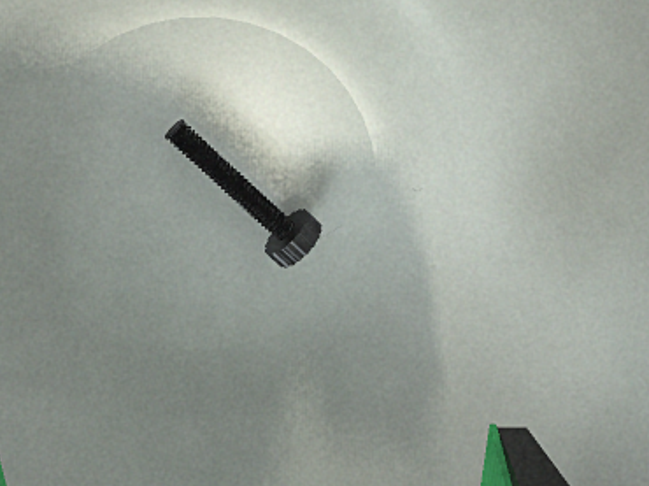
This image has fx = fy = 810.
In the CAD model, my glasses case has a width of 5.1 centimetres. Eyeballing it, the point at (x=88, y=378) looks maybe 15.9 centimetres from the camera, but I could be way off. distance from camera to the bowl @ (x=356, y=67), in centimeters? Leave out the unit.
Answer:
12.7
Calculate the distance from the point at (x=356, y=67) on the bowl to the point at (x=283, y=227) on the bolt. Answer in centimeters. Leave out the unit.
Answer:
2.8
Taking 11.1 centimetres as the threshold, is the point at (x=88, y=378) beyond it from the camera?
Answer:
yes
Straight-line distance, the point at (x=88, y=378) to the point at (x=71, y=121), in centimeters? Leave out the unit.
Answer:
4.4
